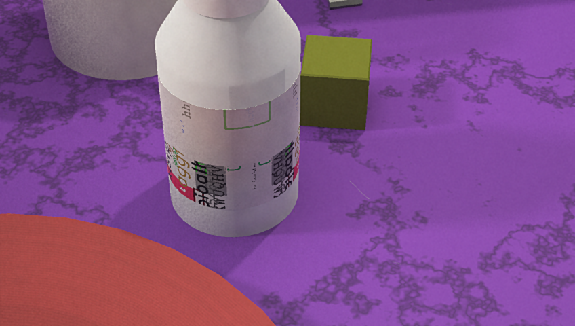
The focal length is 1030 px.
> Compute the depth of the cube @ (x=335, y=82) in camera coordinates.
0.417 m
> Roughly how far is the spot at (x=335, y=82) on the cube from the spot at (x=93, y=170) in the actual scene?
0.104 m
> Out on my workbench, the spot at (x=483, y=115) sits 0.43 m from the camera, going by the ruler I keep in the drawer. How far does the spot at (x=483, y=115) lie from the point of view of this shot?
0.43 m
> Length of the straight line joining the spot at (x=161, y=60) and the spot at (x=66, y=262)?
0.076 m
